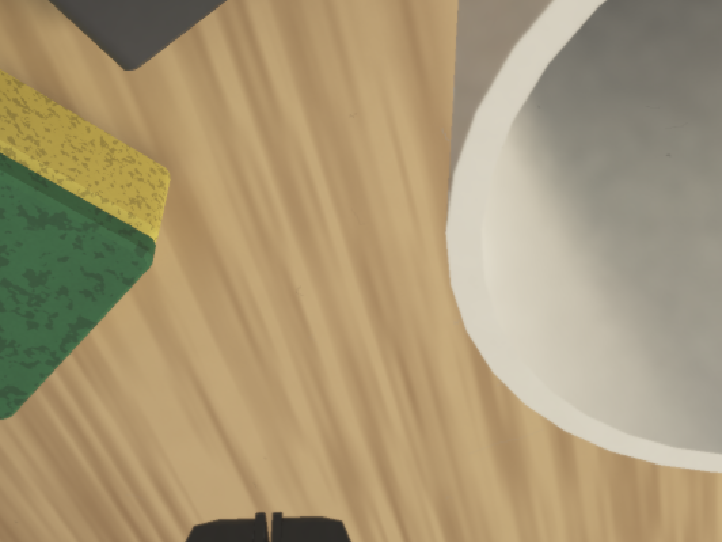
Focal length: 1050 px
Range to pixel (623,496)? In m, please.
Depth: 0.288 m.

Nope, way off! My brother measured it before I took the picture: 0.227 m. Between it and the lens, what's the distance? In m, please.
It's 0.227 m, as stated.

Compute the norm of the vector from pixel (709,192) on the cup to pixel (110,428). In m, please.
0.14 m

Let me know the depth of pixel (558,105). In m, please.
That's 0.11 m.

